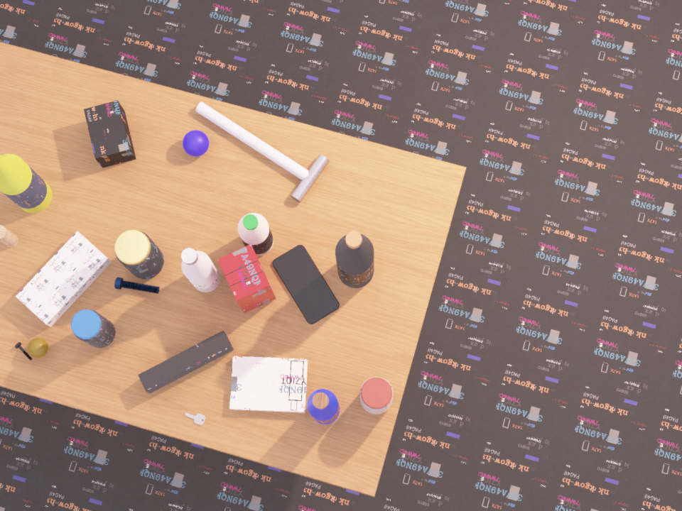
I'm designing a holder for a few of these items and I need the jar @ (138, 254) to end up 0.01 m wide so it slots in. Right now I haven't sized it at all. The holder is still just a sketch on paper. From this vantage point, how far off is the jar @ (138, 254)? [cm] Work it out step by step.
Actual size ≈ 7.5 cm
Endpoints: (125, 267), (152, 240)
Size in pixels = √((152 − 125)² + (267 − 240)²) = 38 px
Focal length ≈ 1150 px
Depth = focal length × actual size / size in pixels = 1150 × 7.5 / 38 = 227.0 cm
